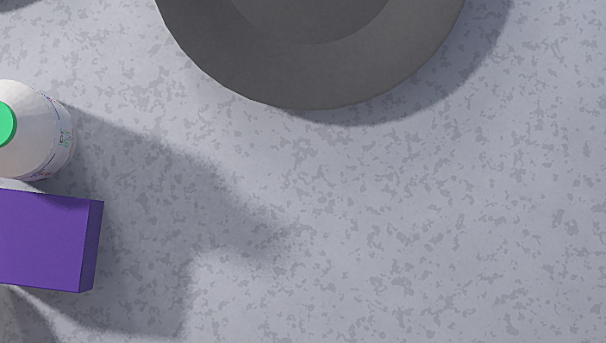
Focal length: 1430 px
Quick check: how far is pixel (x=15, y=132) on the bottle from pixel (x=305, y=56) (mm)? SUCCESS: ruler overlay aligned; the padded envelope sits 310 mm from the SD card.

About 224 mm.

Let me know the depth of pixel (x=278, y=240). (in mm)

About 989 mm.

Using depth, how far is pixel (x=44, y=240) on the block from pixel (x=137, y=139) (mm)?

About 107 mm.

